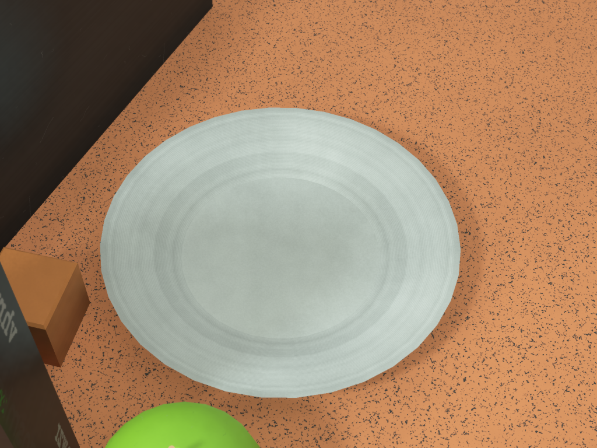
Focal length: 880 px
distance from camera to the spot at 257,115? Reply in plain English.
50.5 cm from the camera.

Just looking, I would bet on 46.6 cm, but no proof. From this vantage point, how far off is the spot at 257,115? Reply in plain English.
Maybe 50.5 cm.

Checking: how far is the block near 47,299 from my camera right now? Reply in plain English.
I'd estimate 40.4 cm.

